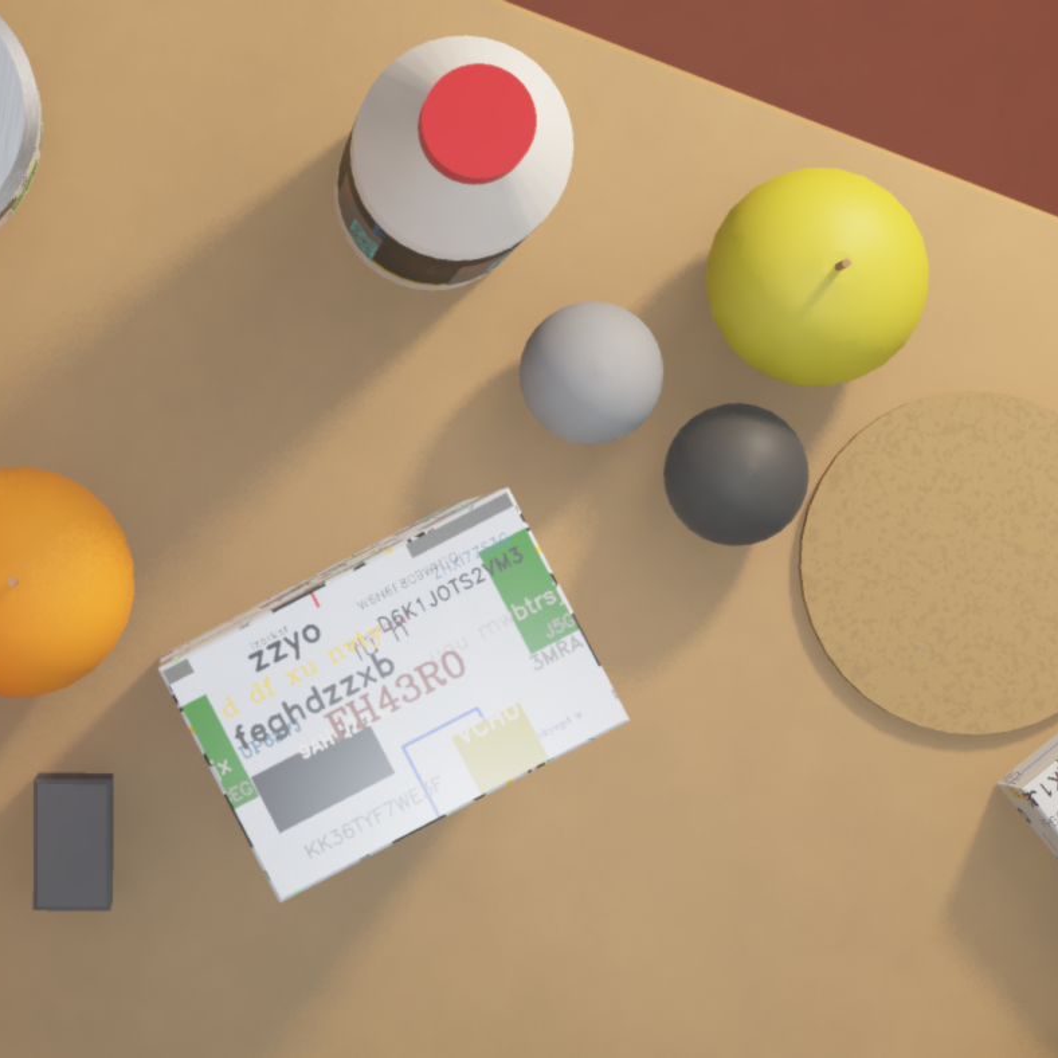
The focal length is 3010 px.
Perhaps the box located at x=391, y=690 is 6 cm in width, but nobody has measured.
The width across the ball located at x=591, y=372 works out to 4.2 cm.
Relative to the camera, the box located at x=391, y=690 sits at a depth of 74.8 cm.
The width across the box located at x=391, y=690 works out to 6.8 cm.
